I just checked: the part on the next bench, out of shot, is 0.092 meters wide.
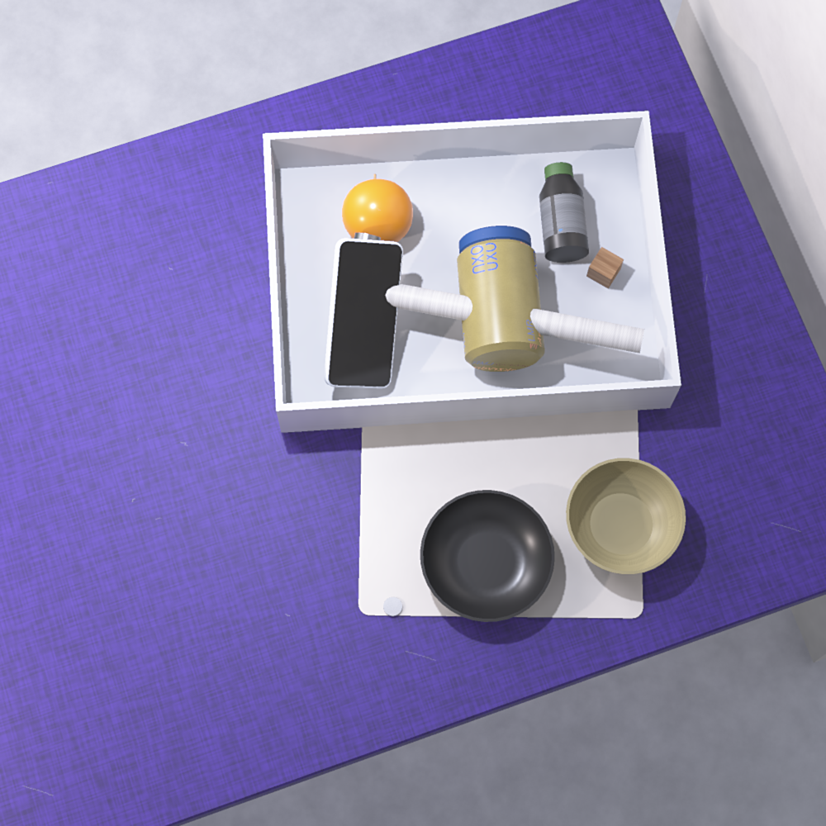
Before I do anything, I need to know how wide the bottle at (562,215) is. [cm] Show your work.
Depth ≈ 184.3 cm
Edges: (541, 214), (584, 210)
Apparent size = √((584 - 541)² + (214 - 210)²) = 43 px
Focal length ≈ 1770 px
Physical size = depth × apparent size / focal length = 184.3 × 43 / 1770 = 4.5 cm
